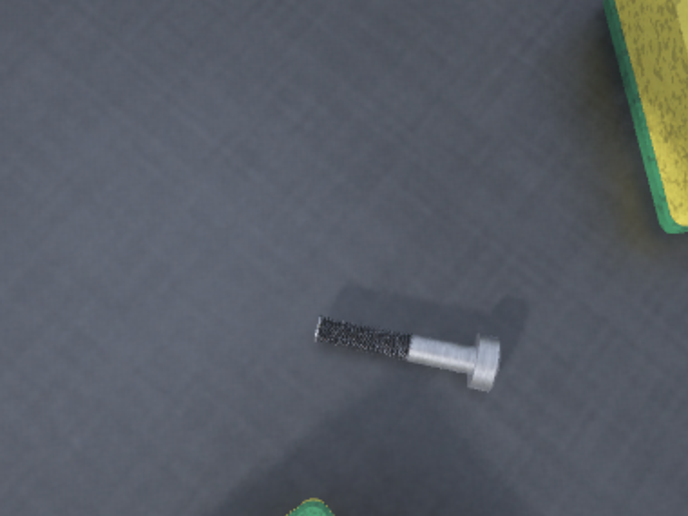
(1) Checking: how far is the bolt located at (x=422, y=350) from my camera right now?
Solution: 0.19m
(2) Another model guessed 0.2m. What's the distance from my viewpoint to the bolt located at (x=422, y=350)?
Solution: 0.19m
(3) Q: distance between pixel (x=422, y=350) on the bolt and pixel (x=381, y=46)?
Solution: 0.07m
